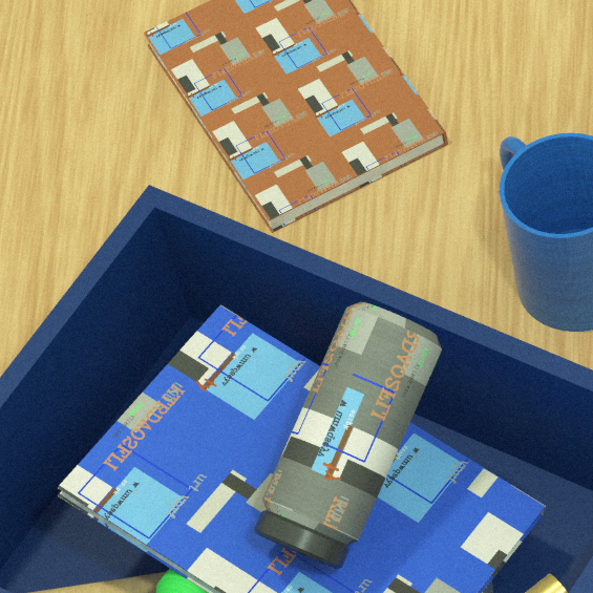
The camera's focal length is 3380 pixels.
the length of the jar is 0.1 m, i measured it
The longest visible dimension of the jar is 0.1 m.
